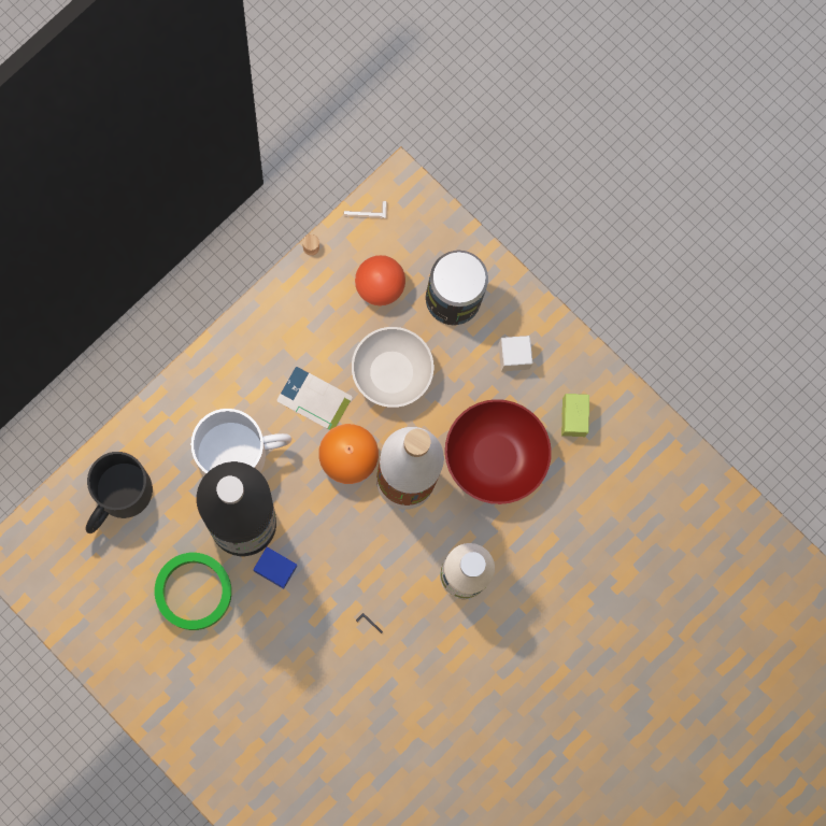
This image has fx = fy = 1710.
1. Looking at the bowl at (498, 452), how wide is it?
About 0.14 meters
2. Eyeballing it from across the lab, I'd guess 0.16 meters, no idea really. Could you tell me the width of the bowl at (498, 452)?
About 0.14 meters
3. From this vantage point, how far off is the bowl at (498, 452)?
About 2.24 meters
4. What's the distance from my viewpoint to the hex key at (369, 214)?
About 2.3 meters
